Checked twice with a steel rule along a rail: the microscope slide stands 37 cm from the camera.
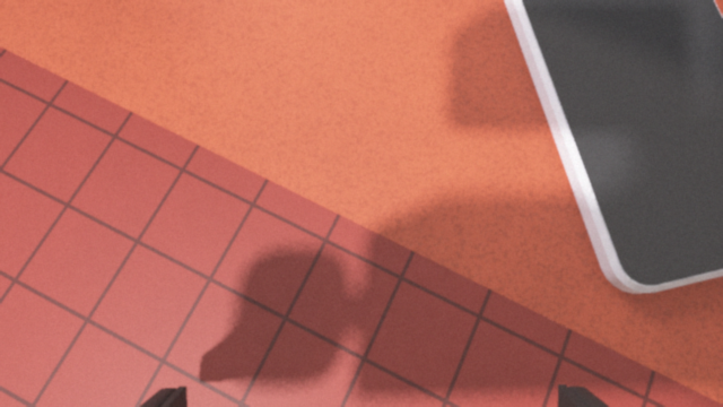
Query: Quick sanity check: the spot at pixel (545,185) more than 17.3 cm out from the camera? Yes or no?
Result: No
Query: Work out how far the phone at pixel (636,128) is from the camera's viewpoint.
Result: Along the camera's viewing axis, the phone at pixel (636,128) is 13.1 cm out.
